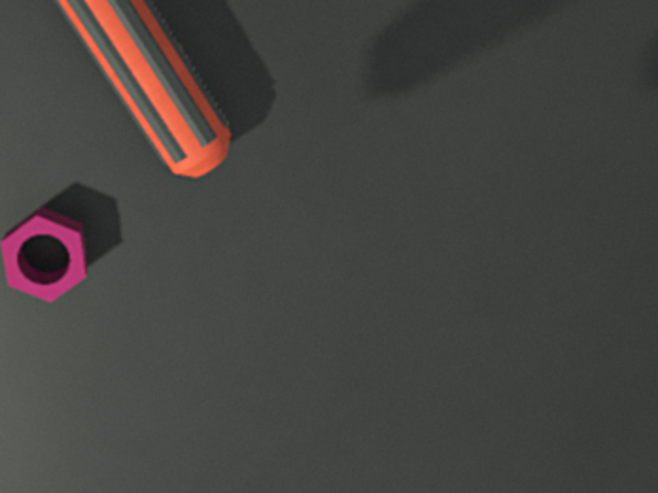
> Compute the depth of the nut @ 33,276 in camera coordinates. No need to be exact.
It's roughly 17 cm from the lens.
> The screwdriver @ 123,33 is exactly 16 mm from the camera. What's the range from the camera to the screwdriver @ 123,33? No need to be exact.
I think there's been a mix-up: it looks like 16 cm, not 16 mm.
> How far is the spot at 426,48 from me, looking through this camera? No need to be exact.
Somewhere near 18 cm.
